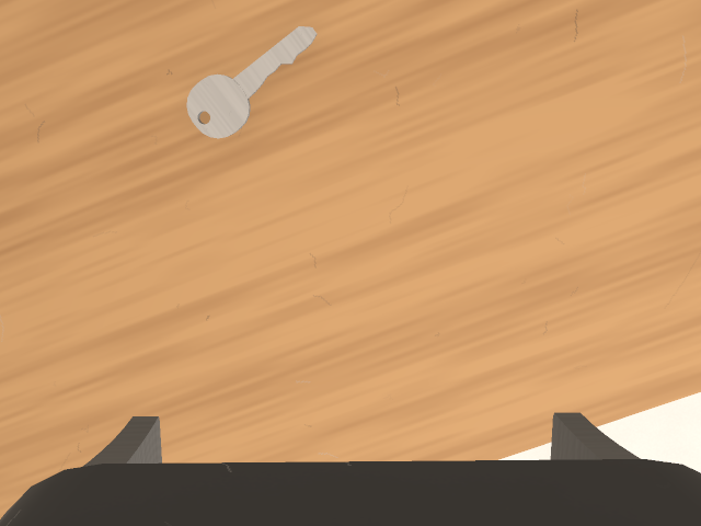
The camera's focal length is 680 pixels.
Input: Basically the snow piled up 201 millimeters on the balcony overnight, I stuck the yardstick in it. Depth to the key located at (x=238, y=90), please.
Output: 210 millimeters.
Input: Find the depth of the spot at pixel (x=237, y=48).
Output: 211 millimeters.
